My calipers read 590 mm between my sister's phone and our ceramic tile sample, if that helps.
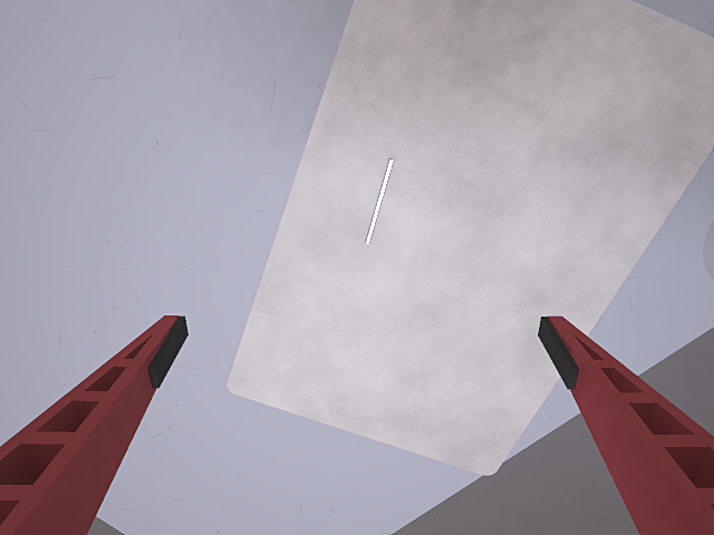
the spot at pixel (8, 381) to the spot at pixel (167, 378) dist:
157 mm
